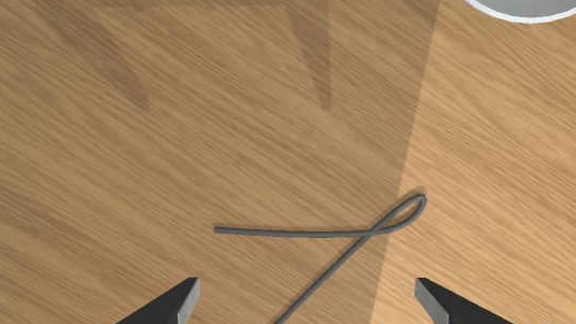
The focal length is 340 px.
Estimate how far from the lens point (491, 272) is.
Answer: About 244 millimeters.
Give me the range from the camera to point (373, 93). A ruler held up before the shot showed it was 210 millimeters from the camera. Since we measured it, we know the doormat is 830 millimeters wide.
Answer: The depth is 210 millimeters.
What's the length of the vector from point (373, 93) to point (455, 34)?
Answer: It comes to 60 millimeters.
